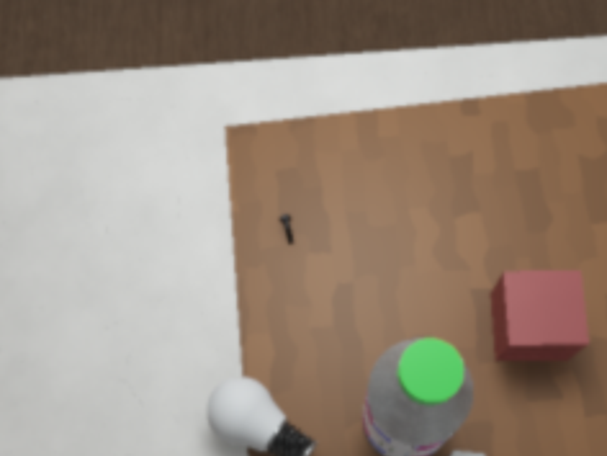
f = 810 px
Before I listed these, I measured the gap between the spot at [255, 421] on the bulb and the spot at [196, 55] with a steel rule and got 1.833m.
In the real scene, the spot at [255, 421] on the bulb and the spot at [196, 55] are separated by 1.833m, point to point.
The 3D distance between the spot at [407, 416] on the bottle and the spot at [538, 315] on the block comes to 0.203m.
